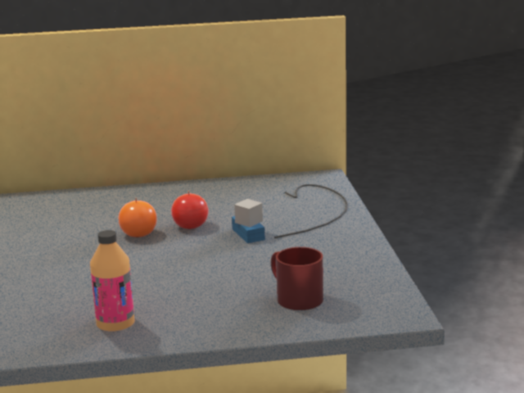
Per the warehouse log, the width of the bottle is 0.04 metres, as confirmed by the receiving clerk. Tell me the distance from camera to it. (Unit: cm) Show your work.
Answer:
Real span: about 4.0 cm (your figure)
Edges: (91, 282), (130, 278)
Span in pixels = sqrt((130 - 91)^2 + (282 - 278)^2) = 39 px
Focal length: about 960 px
Depth = focal length * real span / span in pixels = 960 * 4.0 / 39 = 98.5 cm
